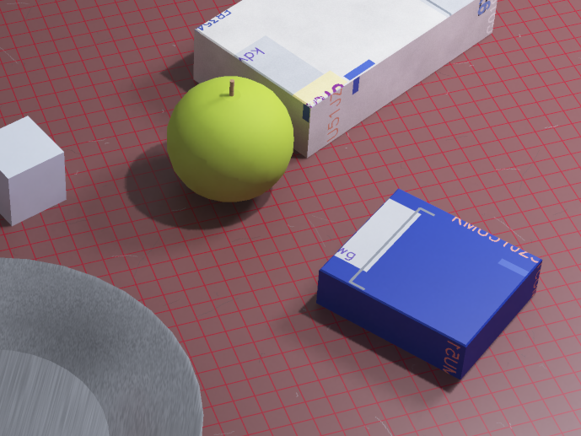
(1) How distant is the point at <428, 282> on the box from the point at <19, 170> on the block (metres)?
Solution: 0.23m
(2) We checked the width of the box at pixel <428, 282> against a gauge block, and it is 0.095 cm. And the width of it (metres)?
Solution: That 0.095 cm doesn't fit this picture. I'd estimate 0.095m.
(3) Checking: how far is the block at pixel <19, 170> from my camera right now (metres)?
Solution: 1.089m
